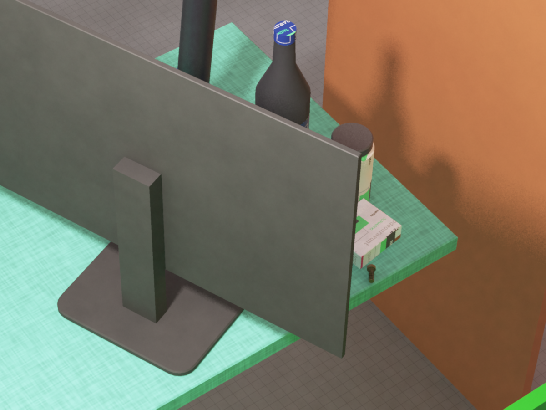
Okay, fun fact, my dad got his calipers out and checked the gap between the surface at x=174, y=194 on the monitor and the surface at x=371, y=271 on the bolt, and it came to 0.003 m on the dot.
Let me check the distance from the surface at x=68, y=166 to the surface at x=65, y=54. Approx. 0.2 m.
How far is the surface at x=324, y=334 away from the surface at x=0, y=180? Approx. 0.52 m.
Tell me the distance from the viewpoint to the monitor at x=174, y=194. Approx. 2.09 m.
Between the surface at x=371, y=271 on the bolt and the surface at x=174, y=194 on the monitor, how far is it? 0.003 m can't be right. It looks like about 0.37 m.
